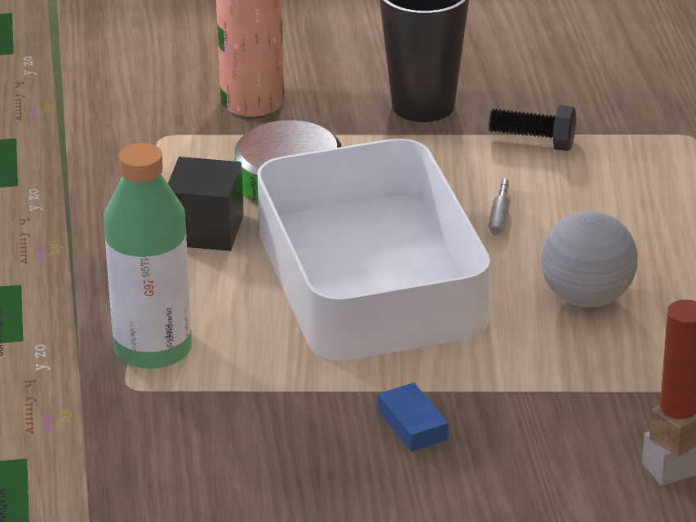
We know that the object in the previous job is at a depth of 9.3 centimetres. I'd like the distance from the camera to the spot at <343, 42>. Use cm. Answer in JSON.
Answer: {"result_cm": 226}
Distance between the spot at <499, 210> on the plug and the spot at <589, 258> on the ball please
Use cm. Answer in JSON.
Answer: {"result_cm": 15}
